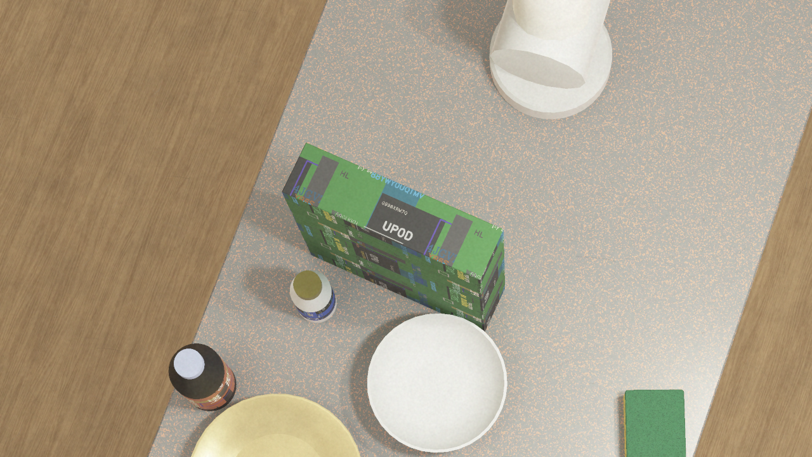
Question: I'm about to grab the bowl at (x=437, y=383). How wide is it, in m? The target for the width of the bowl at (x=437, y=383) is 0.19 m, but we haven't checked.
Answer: 0.15 m.

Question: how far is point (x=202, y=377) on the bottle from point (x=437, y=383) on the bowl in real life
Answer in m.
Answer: 0.27 m.

